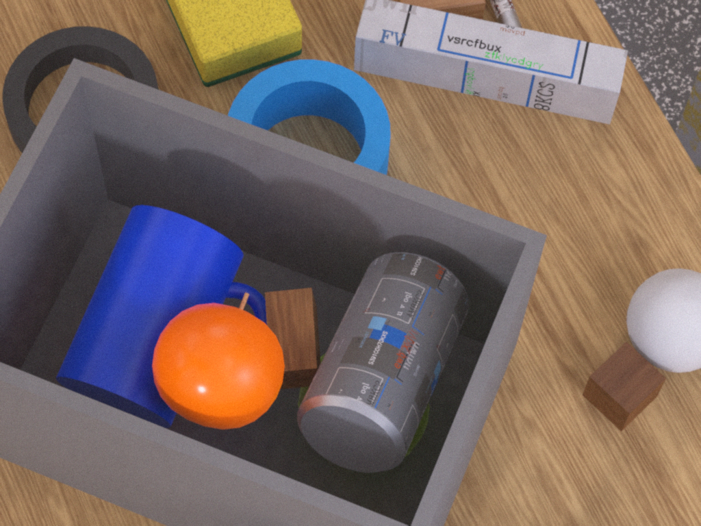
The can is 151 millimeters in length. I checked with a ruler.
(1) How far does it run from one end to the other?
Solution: 151 millimeters
